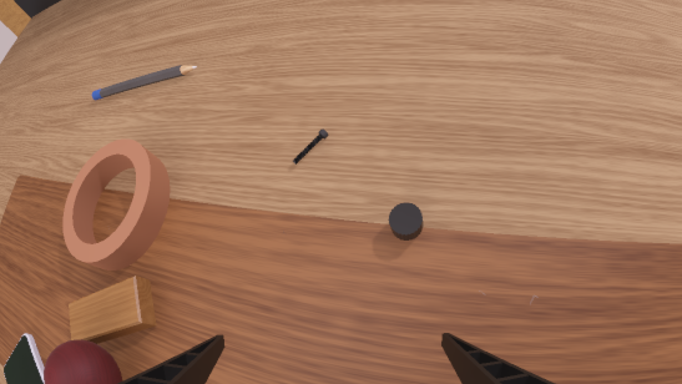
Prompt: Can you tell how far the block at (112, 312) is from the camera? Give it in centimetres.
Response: roughly 20.3 centimeters

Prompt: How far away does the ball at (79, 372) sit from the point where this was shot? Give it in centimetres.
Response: roughly 15.9 centimeters

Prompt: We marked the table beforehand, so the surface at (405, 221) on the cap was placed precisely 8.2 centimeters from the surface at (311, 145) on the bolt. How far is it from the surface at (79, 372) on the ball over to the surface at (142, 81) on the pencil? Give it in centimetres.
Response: roughly 26.6 centimeters

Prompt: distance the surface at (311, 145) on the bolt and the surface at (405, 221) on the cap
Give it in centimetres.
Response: 8.2 centimeters

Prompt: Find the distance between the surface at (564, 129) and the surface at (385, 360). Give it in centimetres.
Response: roughly 17.4 centimeters

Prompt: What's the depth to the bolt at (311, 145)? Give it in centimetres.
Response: roughly 23.3 centimeters

